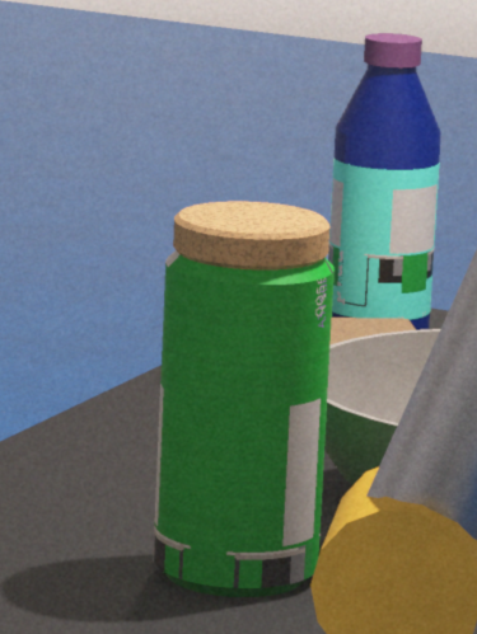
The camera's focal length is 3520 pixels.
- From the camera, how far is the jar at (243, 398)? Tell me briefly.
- Close to 141.8 cm.
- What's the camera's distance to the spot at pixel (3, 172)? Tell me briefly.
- Its depth is about 533.5 cm.
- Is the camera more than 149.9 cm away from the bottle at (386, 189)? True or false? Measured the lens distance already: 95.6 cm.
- False.
